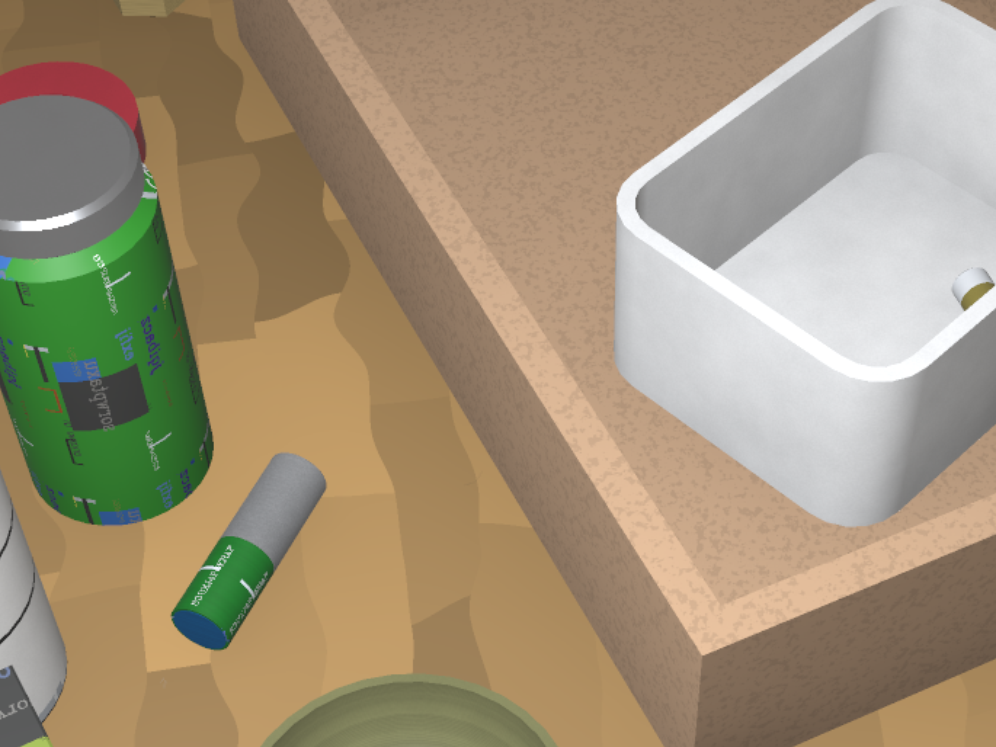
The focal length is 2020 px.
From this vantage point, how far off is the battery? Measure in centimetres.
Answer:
That's 65.5 cm.
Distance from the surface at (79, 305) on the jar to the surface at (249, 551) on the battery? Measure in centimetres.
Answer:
approx 10.2 cm
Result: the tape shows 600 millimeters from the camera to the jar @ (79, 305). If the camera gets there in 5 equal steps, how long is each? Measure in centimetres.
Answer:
That comes to 12 cm.
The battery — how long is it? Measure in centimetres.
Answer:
7.3 cm.
